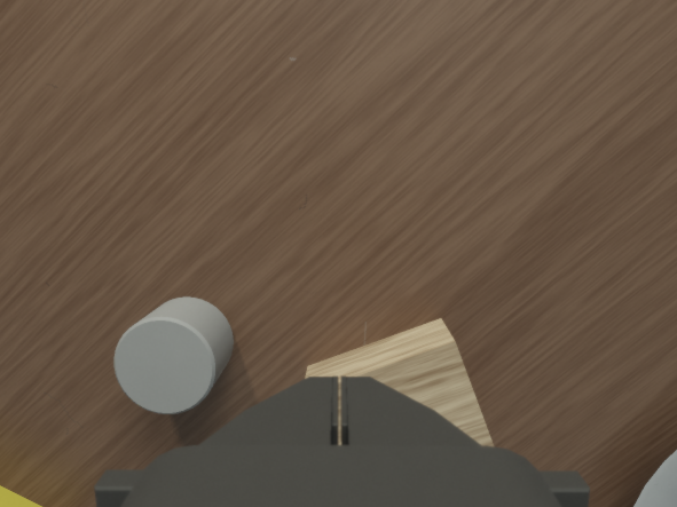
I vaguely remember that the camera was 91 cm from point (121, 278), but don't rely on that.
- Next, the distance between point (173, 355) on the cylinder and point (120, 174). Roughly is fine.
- about 8 cm
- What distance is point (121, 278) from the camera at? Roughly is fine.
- about 23 cm
